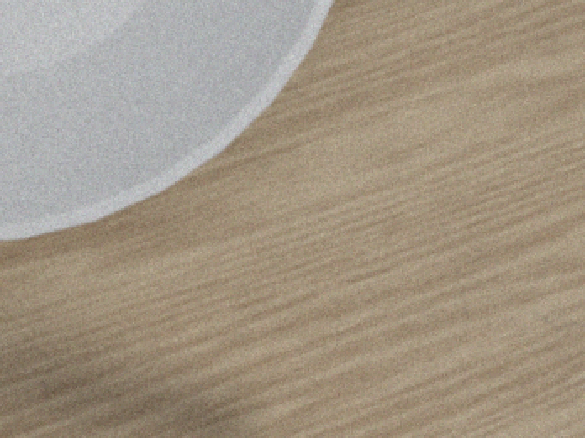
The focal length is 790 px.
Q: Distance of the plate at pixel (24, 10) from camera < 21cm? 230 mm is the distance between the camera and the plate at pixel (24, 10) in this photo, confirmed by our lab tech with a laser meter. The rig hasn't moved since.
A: No
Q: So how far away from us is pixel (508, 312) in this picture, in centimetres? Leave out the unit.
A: 26.3
